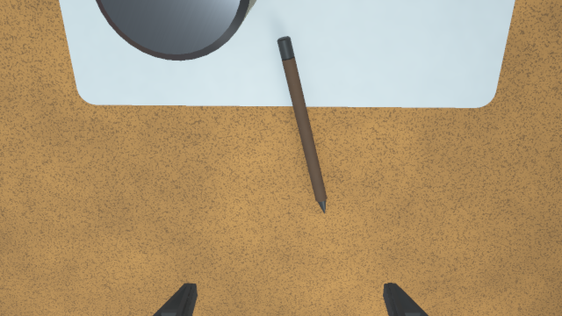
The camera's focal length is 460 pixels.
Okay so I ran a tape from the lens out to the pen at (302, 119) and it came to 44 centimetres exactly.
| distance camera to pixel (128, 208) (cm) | 51 |
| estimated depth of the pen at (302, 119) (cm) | 44 |
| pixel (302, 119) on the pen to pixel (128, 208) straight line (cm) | 22 |
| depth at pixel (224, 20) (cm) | 27 |
